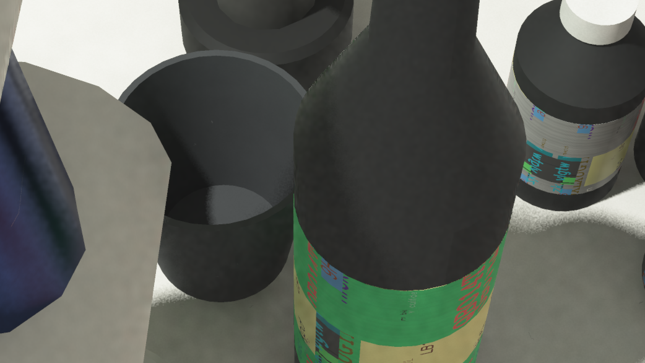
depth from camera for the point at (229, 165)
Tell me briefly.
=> 0.672 m from the camera.
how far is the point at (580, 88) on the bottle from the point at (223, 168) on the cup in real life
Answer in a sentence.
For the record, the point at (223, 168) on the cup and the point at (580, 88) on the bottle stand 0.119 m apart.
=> That's given as 0.119 m.
